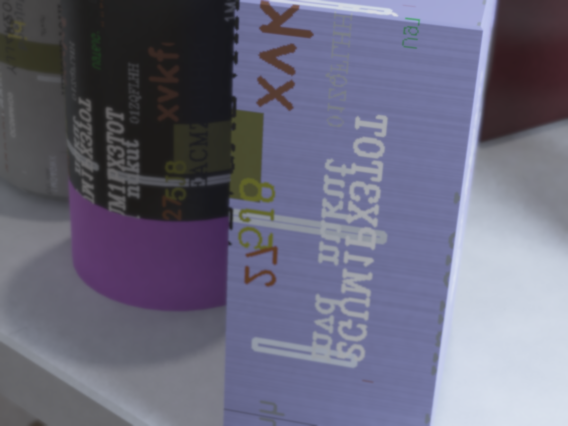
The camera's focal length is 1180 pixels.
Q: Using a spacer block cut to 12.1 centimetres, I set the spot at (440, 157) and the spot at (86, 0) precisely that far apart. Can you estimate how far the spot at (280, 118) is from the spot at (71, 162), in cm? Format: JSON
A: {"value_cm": 12.1}
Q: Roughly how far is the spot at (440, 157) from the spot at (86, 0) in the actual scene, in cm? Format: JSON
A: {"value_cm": 12.1}
